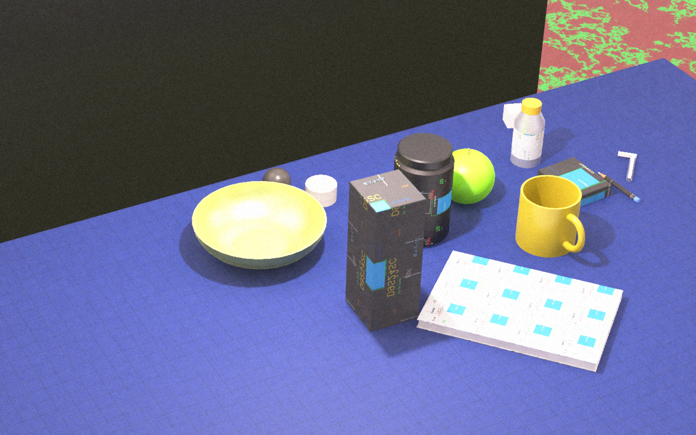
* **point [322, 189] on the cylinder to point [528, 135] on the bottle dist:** 0.33 meters
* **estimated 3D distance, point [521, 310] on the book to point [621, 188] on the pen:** 0.36 meters
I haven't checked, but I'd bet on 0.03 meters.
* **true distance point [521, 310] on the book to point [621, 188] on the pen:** 0.36 meters
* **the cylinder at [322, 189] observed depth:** 2.25 meters
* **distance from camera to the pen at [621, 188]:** 2.32 meters
